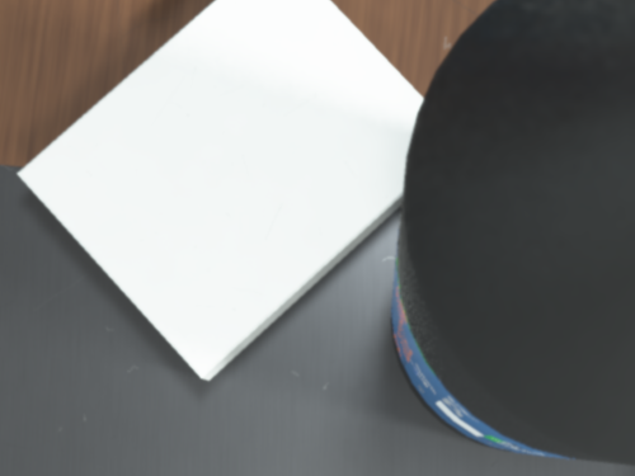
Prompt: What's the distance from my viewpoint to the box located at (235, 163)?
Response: Roughly 17.3in from the viewpoint.

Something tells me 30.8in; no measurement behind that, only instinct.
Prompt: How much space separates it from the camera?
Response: I'd estimate 17.3in.

